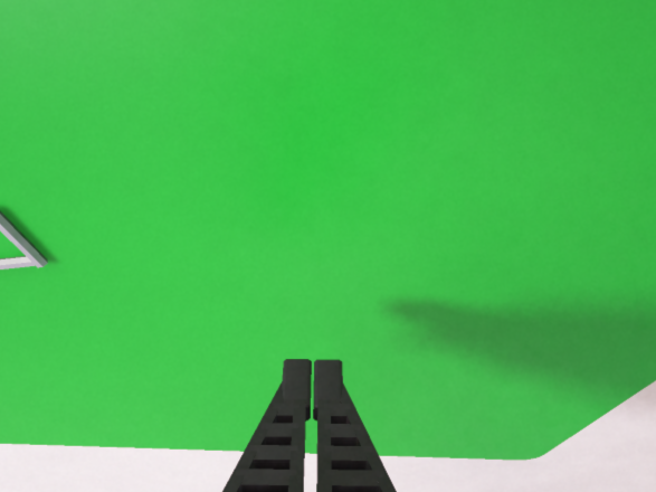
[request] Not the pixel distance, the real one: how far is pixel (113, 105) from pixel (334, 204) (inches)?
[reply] 2.4
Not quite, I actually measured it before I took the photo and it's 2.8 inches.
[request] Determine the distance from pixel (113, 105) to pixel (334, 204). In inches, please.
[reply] 2.8
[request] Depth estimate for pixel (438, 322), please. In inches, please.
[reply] 7.4
